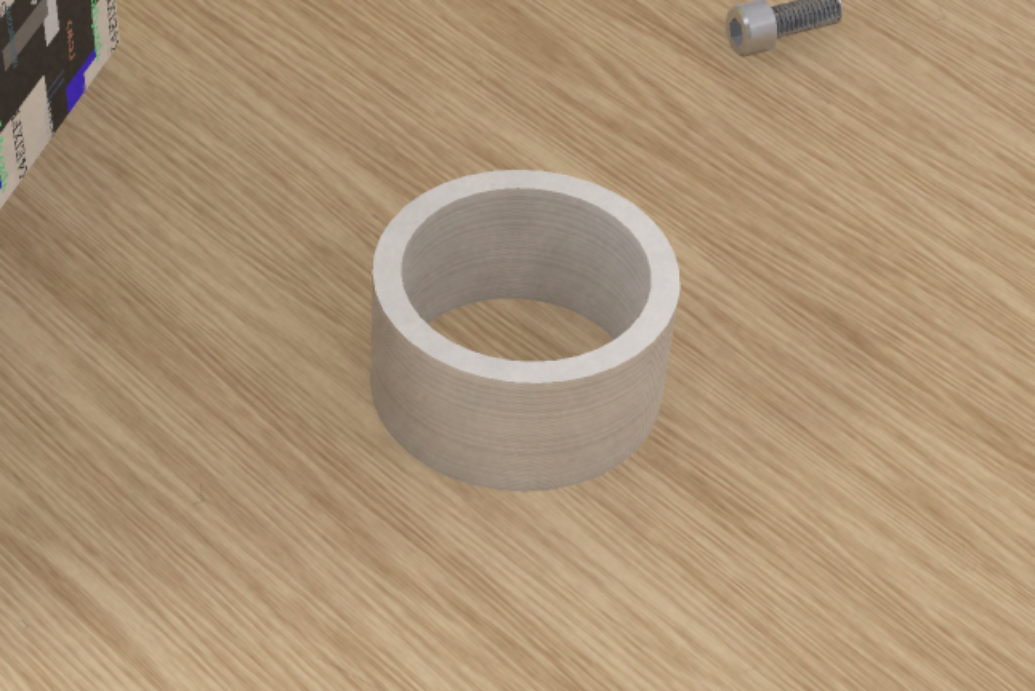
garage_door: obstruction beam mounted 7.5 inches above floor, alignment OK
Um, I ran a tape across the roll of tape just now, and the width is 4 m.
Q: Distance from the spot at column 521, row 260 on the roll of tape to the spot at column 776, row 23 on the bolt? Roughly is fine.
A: 6 inches
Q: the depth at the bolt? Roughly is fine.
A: 33 inches
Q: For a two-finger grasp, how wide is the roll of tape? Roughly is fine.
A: About 4 inches, going by the photo. Is 4 m a typo?
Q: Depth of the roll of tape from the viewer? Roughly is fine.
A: 30 inches
